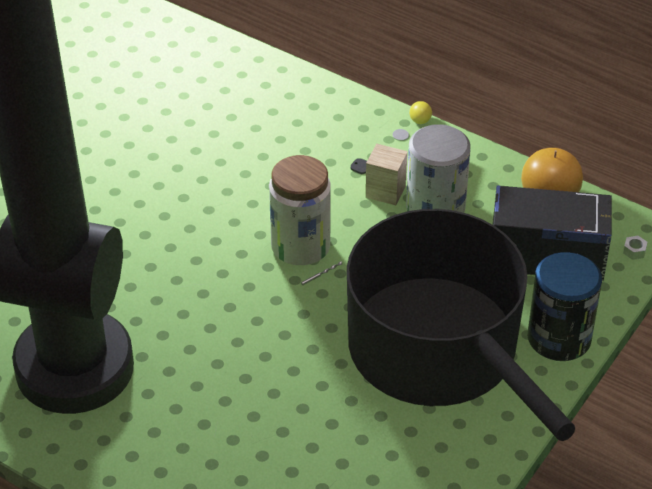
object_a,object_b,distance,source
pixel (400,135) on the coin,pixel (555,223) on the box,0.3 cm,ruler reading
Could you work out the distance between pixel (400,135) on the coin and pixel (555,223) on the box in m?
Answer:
0.3 cm can't be right. It looks like about 0.3 metres.
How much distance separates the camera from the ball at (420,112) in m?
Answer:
2.17 metres
